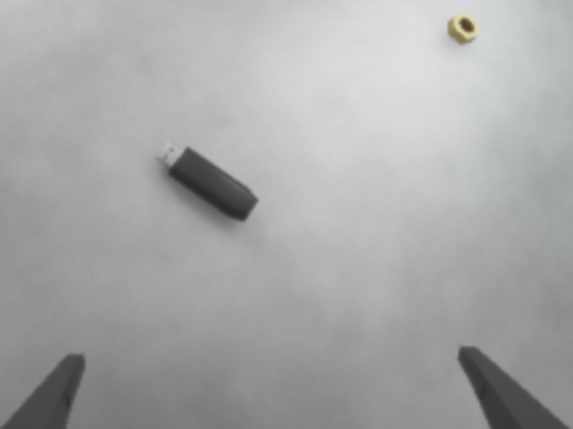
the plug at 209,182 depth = 206 mm
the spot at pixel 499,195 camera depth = 248 mm
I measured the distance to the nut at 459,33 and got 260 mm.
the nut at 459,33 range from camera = 260 mm
